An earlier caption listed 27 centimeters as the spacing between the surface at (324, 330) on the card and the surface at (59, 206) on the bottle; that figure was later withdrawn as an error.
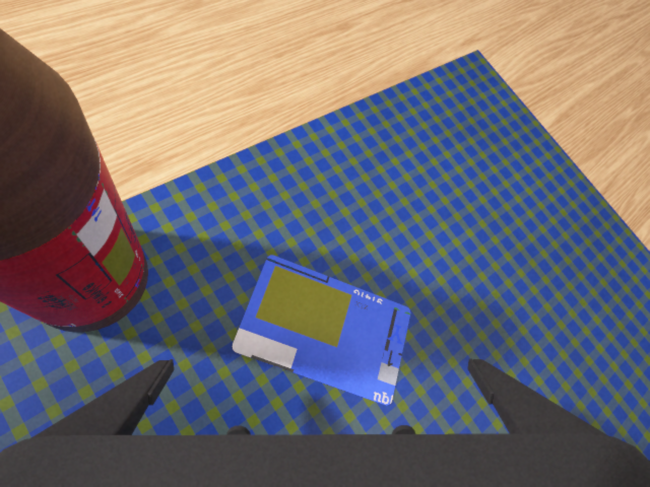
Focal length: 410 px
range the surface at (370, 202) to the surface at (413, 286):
6 centimeters
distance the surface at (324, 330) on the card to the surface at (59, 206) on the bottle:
14 centimeters
